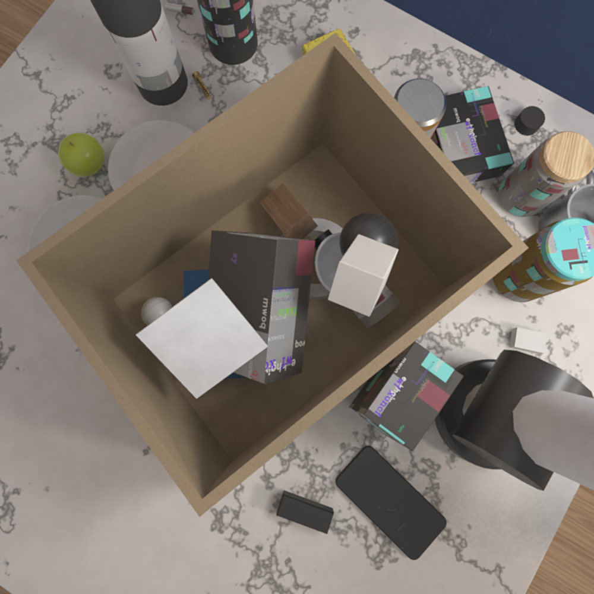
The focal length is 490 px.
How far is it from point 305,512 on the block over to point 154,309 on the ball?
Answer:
32.4 centimetres
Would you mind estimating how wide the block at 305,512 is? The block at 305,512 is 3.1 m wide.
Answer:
About 3.1 centimetres, going by the photo. Is 3.1 m a typo?
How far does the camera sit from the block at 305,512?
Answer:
62.4 centimetres
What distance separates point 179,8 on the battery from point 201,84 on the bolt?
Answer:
13.5 centimetres
